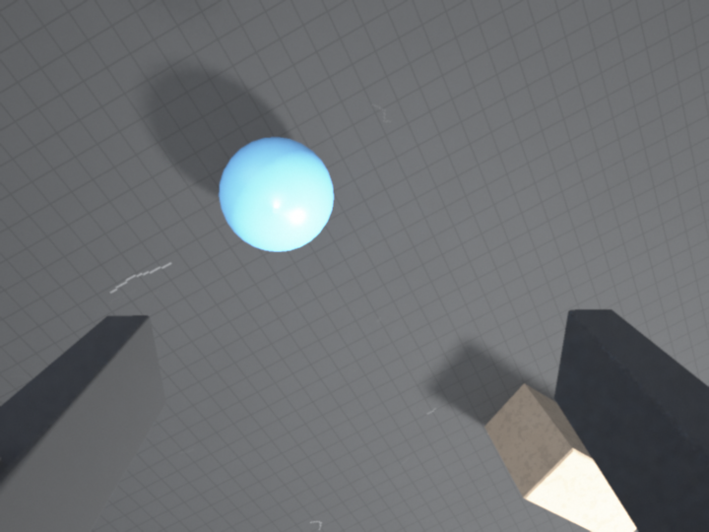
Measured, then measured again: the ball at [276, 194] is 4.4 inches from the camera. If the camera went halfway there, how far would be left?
2.2 inches

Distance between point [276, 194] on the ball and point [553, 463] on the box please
4.8 inches

